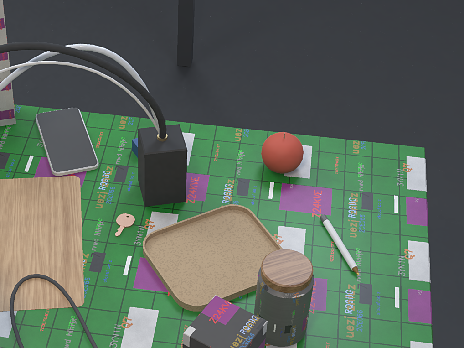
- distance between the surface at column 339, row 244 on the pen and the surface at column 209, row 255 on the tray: 0.2 metres
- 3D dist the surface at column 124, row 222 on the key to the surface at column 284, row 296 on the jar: 0.34 metres
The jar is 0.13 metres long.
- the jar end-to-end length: 0.13 metres
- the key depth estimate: 1.54 metres
